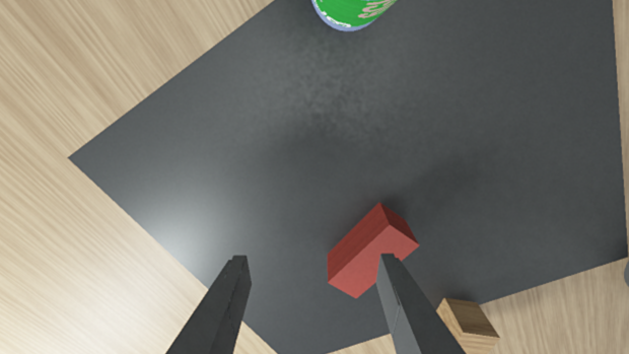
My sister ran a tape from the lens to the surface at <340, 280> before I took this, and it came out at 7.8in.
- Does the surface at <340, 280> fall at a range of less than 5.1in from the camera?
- nope
